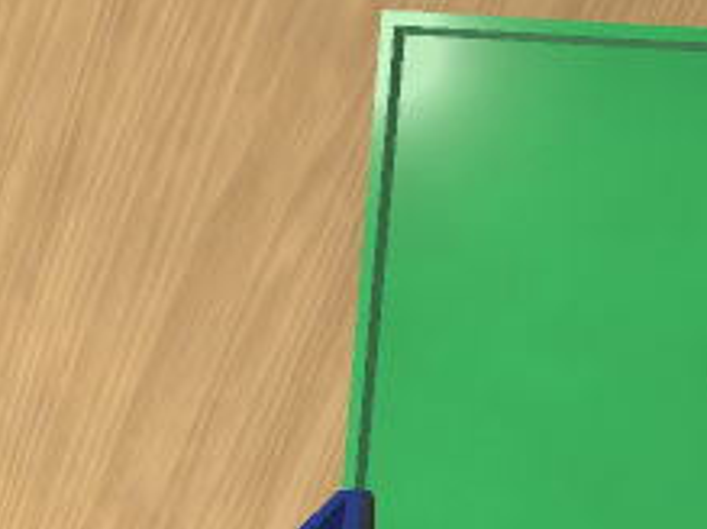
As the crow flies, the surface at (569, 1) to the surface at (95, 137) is 8.1 inches.
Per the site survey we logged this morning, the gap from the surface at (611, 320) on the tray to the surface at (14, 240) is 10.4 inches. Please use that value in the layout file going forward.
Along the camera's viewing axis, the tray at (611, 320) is 15.2 inches out.
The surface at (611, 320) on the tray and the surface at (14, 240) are 10.4 inches apart.
